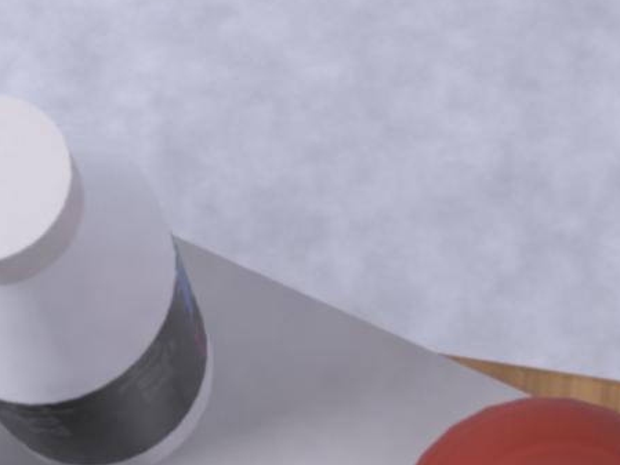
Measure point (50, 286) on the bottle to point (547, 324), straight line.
1019 mm
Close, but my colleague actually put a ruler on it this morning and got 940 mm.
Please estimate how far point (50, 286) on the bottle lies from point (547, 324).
940 mm
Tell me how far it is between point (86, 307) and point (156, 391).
47 mm
